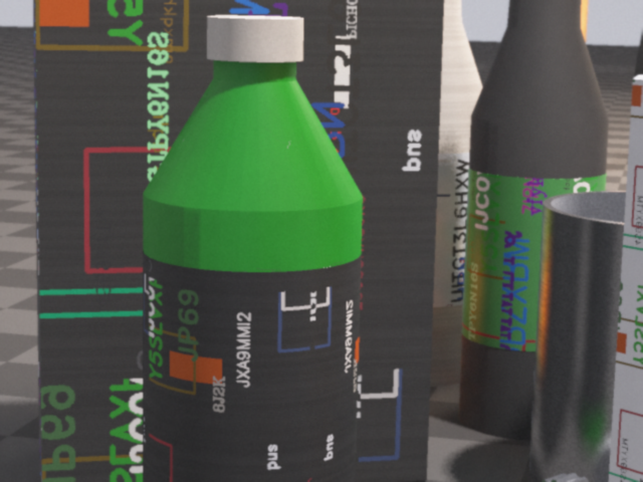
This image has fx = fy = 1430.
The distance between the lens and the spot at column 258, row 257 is 42.4 cm.
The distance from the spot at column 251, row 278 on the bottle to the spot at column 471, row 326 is 22.5 cm.
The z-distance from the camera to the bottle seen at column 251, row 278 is 42.5 cm.
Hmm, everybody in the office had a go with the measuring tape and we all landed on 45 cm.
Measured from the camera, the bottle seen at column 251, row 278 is 45 cm away.
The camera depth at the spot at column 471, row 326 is 66.8 cm.
